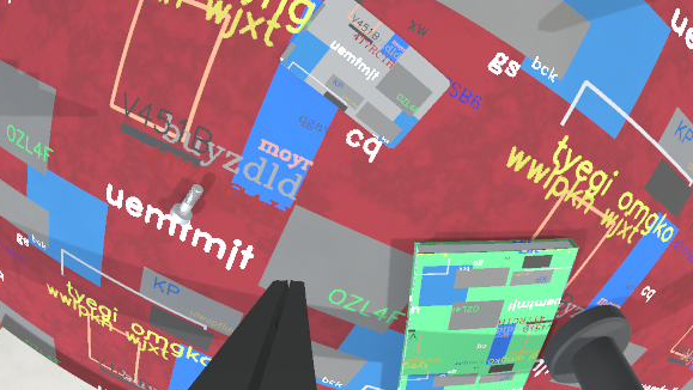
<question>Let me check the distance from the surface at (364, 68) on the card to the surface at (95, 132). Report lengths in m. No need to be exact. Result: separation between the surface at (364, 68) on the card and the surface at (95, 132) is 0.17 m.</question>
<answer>0.17 m</answer>
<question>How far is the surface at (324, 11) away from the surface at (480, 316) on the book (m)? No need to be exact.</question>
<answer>approx. 0.21 m</answer>
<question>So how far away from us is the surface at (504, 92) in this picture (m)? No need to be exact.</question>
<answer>approx. 0.18 m</answer>
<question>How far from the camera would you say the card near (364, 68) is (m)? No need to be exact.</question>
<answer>approx. 0.18 m</answer>
